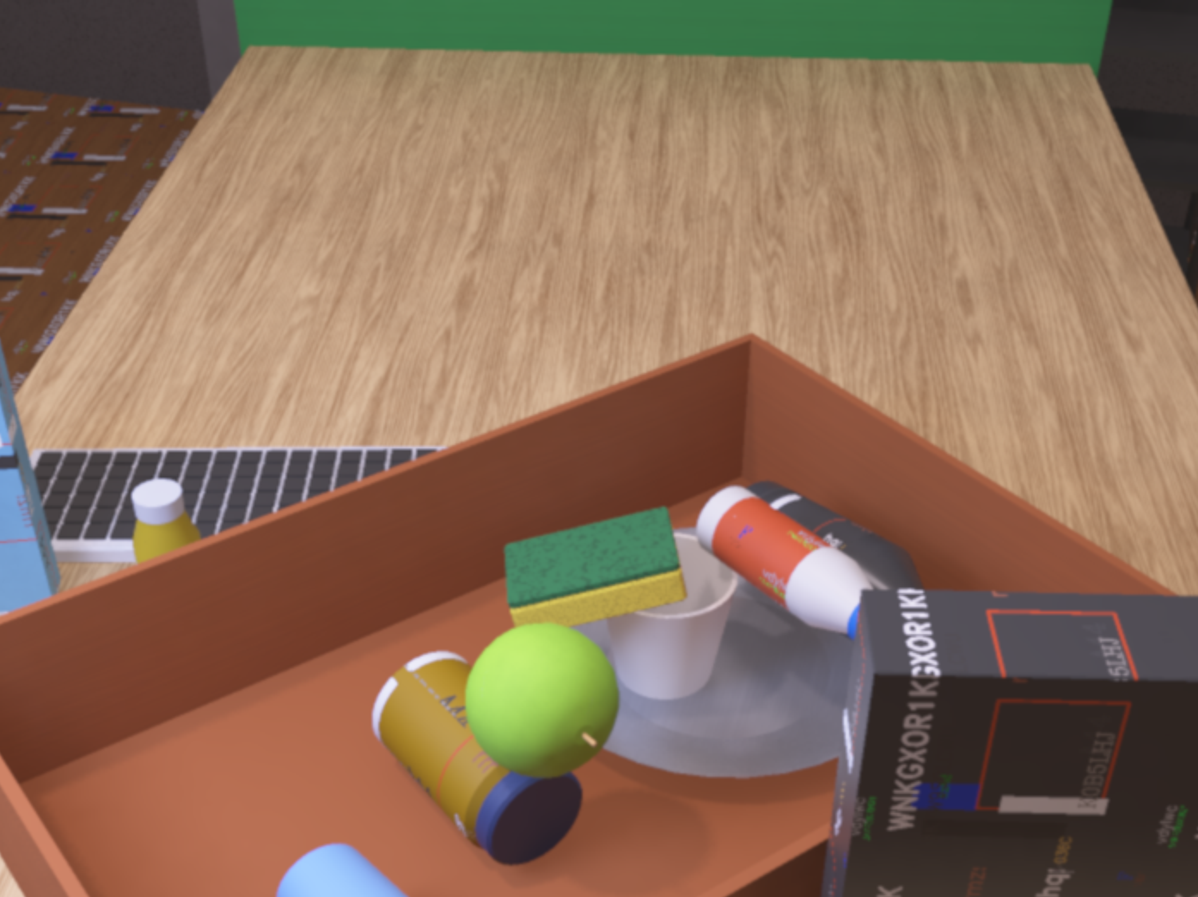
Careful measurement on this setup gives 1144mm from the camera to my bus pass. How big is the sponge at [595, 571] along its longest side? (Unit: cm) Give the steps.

Distance: about 95.7 cm
Edge pixels: (507, 592), (678, 552)
Span in the image = sqrt((678 - 507)^2 + (592 - 552)^2) = 176 px
Focal length: about 1630 px
Actual span = distance * span in the image / focal length = 95.7 * 176 / 1630 = 10.3 cm
